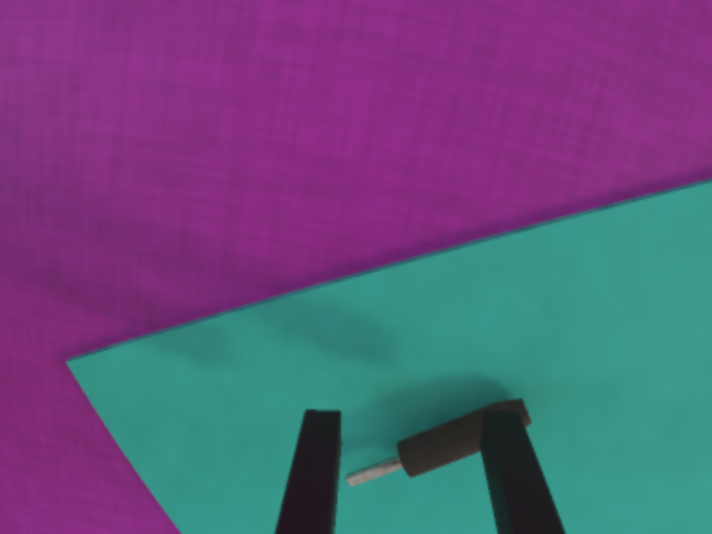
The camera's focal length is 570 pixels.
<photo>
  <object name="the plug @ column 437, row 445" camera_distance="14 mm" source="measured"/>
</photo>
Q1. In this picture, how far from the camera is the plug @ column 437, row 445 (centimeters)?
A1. Roughly 14 centimeters. The 14 mm figure must have the wrong number or unit.

